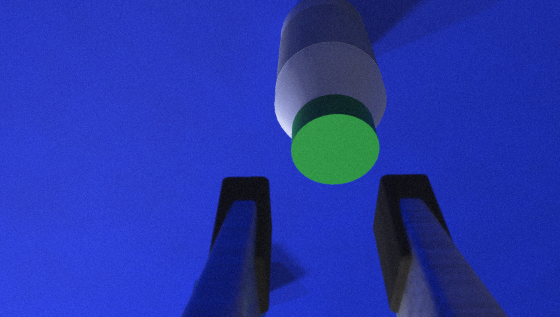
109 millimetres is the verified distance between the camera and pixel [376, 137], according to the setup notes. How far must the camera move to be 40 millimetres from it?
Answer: 69 millimetres
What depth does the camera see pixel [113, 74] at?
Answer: about 188 millimetres
